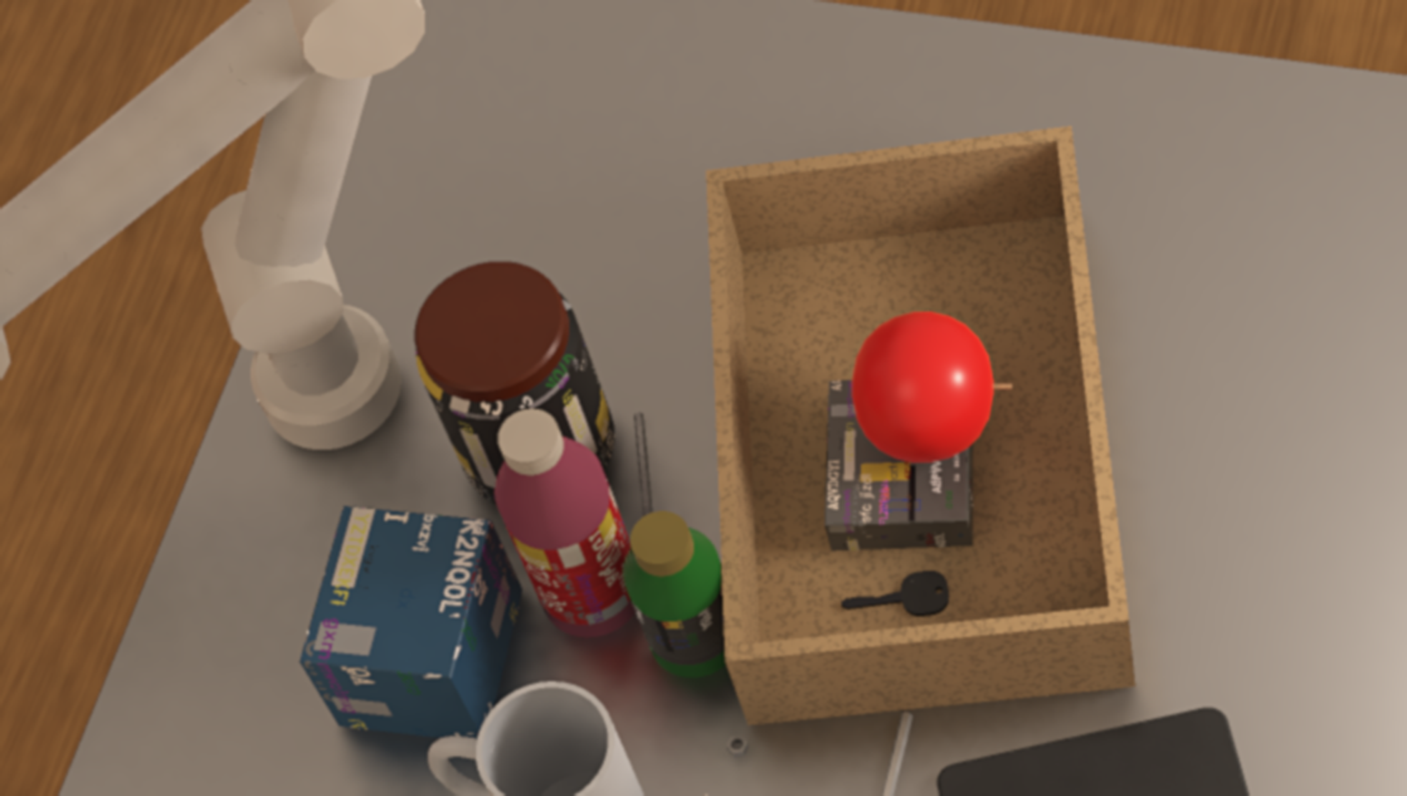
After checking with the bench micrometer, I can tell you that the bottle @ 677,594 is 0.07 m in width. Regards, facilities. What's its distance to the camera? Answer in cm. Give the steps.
Actual span = 7.0 cm (as stated)
Edges: (630, 596), (723, 592)
Apparent span = sqrt((723 - 630)^2 + (596 - 592)^2) = 93 px
Focal length ≈ 3130 px
Distance from the camera = focal length * actual span / apparent span = 3130 * 7.0 / 93 = 235.6 cm
